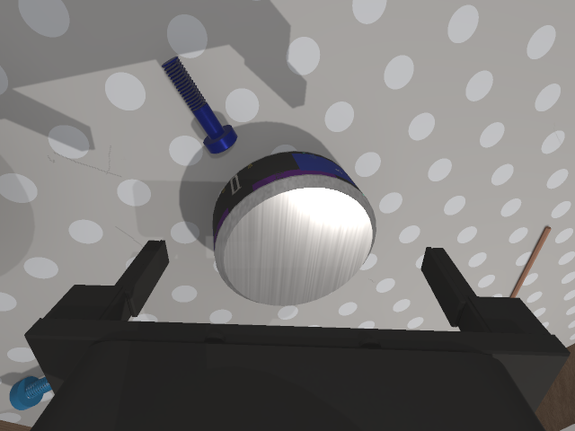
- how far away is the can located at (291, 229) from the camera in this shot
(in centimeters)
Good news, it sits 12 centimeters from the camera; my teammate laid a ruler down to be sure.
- 12 centimeters
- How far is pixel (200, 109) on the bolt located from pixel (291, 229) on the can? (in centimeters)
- 5.2 centimeters
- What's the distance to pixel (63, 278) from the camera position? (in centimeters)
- 14.2 centimeters
